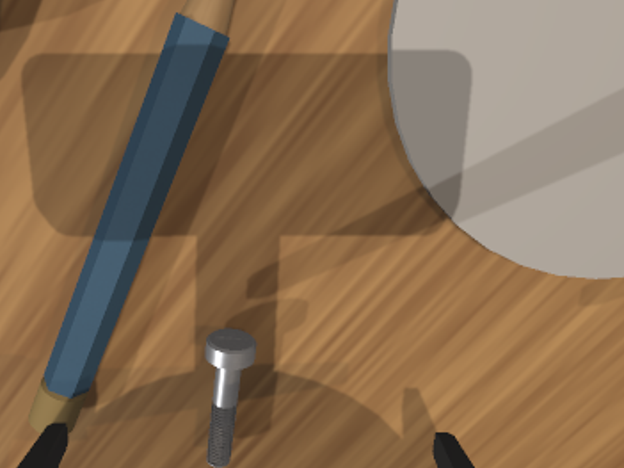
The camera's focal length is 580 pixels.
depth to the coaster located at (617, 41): 4.6 inches
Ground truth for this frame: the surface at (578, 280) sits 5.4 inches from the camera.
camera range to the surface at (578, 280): 5.4 inches
